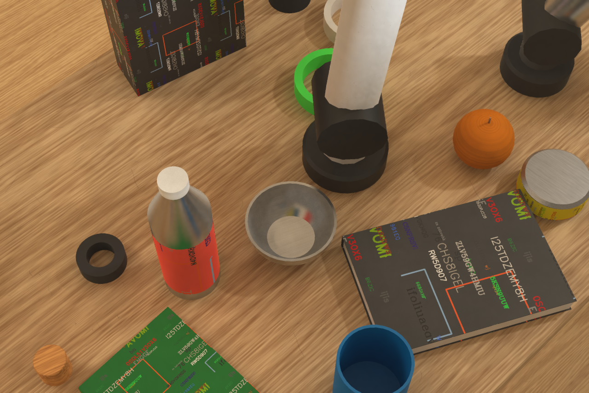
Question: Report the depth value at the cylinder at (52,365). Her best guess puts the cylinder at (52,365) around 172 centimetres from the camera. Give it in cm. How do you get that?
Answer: True span ~ 3.4 cm
Edges: (38, 374), (66, 356)
Span in the image = sqrt((66 - 38)**2 + (374 - 356)**2) = 33 px
Focal length ~ 910 px
Distance from the camera = focal length * true span / span in the image = 910 * 3.4 / 33 = 93.8 cm
